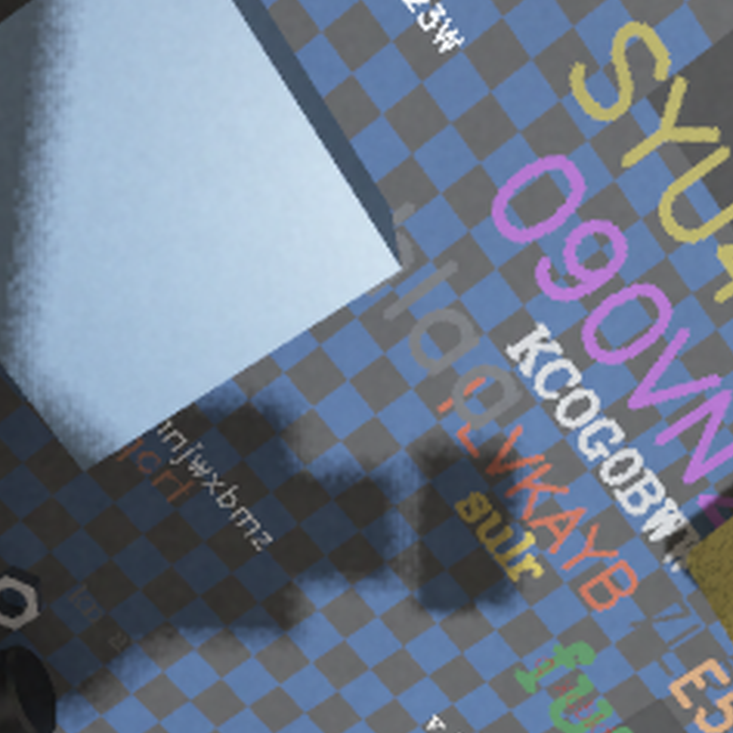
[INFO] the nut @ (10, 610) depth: 24 centimetres
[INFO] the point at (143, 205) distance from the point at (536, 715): 13 centimetres
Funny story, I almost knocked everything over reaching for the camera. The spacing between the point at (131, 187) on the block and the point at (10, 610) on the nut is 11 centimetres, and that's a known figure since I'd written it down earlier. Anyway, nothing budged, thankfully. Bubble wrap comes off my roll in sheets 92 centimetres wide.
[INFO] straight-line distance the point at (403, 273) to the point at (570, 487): 5 centimetres
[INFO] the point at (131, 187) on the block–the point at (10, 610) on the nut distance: 11 centimetres
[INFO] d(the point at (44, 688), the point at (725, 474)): 14 centimetres
